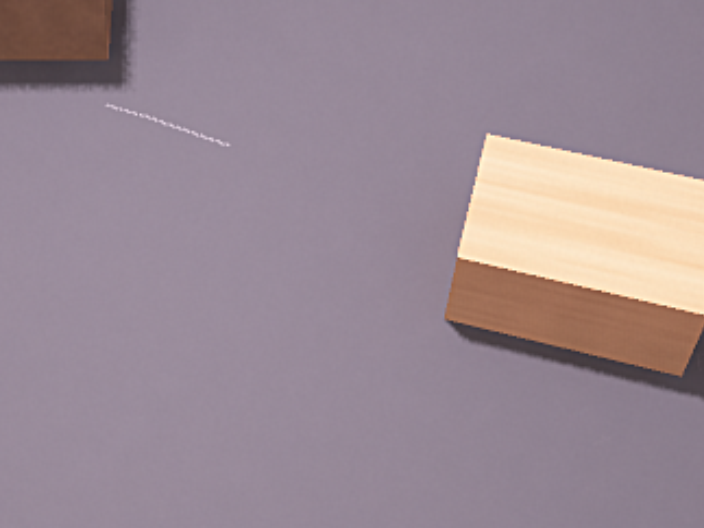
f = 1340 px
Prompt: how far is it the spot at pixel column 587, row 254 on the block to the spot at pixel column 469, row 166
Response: Estimated: 4.8cm.

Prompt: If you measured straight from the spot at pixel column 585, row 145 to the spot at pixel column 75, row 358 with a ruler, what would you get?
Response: About 12.5cm, straight-line.

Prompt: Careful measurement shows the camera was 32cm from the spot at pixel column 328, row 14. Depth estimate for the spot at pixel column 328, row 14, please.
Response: The depth is 32cm.

